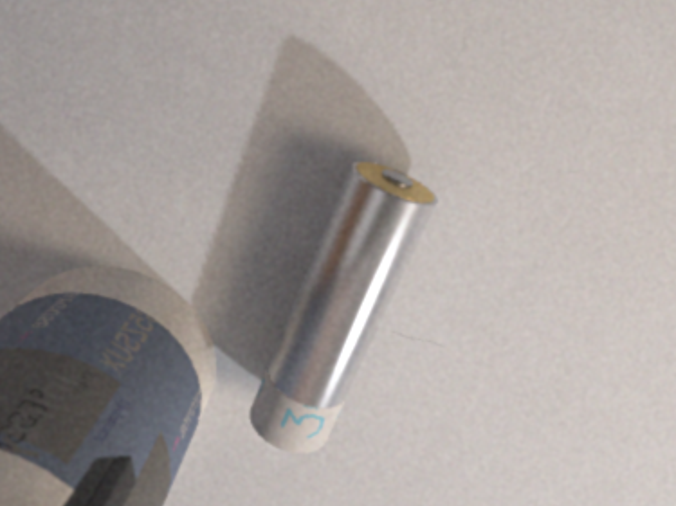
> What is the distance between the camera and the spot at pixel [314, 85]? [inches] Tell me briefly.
Approximately 5.8 inches.
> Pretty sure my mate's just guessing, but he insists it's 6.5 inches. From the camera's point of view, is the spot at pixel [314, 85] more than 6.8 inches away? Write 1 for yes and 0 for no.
0
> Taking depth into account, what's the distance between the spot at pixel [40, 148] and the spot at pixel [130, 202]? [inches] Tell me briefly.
They're about 0.9 inches apart.
